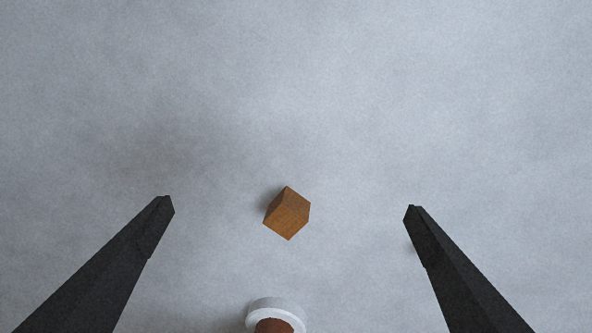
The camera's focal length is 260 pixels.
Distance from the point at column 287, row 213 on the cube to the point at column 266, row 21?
Approximately 17.2 centimetres
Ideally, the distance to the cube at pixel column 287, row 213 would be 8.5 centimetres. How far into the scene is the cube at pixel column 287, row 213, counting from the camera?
Approximately 25.4 centimetres
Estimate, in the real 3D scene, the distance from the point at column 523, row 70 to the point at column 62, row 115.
Approximately 43.7 centimetres
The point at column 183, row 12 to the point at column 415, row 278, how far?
Approximately 37.7 centimetres
